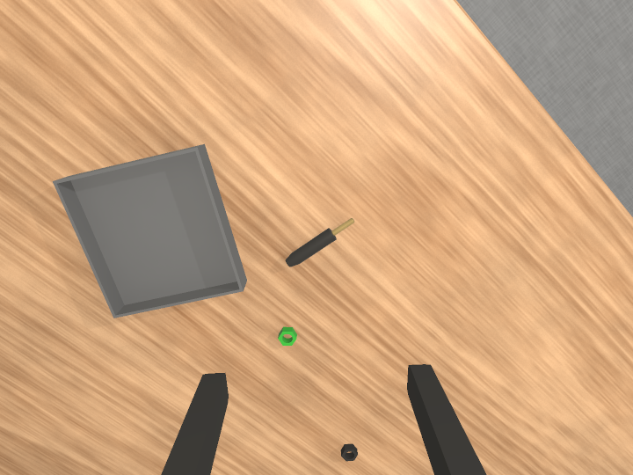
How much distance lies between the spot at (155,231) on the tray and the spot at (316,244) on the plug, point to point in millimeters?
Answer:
116
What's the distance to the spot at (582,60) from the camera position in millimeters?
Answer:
822
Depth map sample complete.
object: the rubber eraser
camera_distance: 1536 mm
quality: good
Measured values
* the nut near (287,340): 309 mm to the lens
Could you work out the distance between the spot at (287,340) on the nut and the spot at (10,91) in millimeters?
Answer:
246
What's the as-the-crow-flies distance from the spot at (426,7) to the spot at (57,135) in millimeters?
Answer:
243
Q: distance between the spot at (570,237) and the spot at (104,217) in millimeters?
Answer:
325
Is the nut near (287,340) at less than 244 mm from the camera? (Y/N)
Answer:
N
